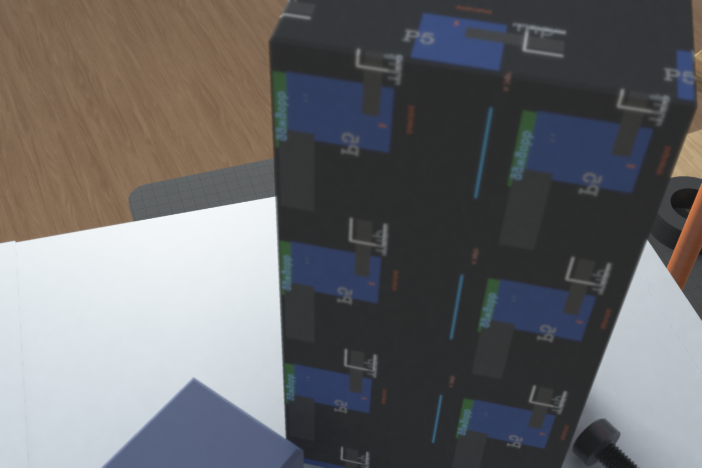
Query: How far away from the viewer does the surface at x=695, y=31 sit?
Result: 234.8 cm
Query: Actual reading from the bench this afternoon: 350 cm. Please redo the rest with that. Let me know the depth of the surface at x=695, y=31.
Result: 350 cm
